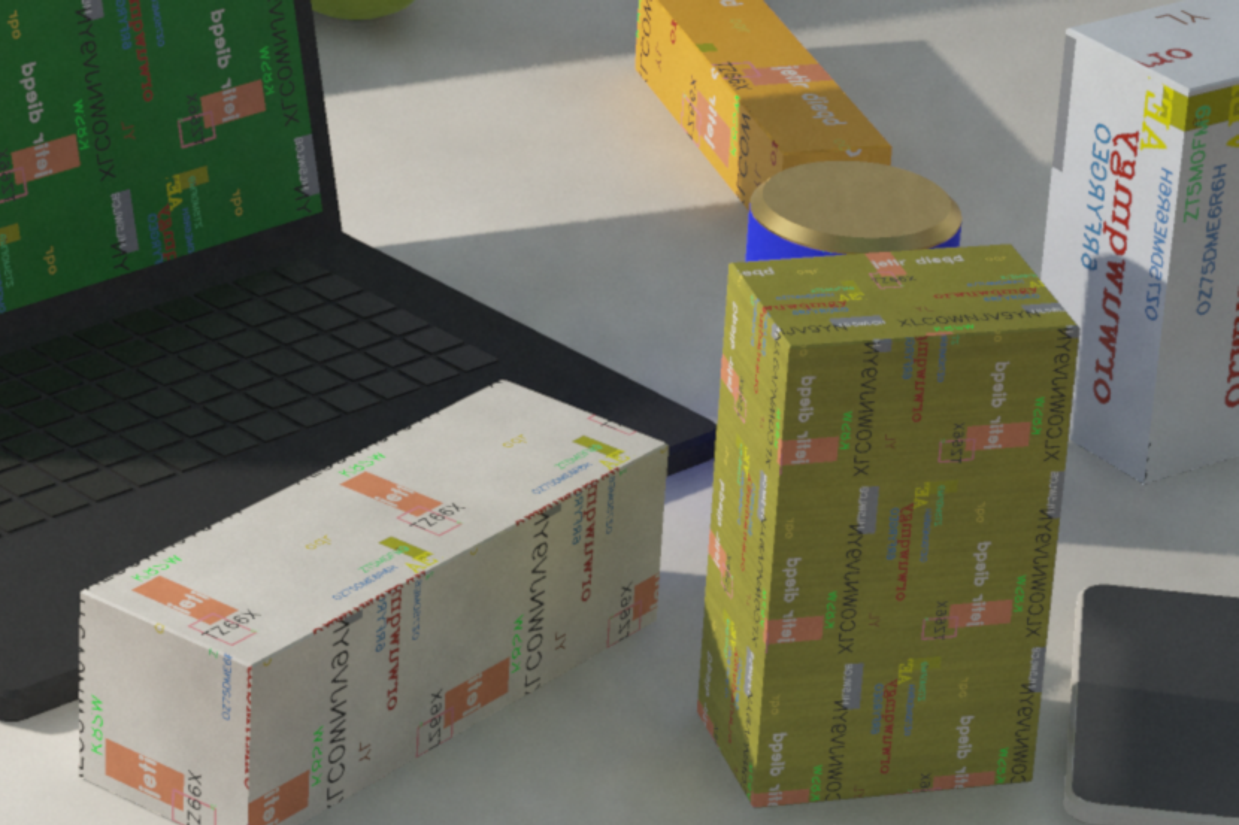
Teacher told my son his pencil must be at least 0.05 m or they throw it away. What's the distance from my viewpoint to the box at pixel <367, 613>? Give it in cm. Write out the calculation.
Physical span ≈ 9.6 cm
Endpoints: (307, 479), (440, 743)
Span in the image = √((440 − 307)² + (743 − 479)²) = 296 px
Focal length ≈ 5210 px
Distance = focal length × physical span ÷ span in the image = 5210 × 9.6 ÷ 296 = 169.0 cm
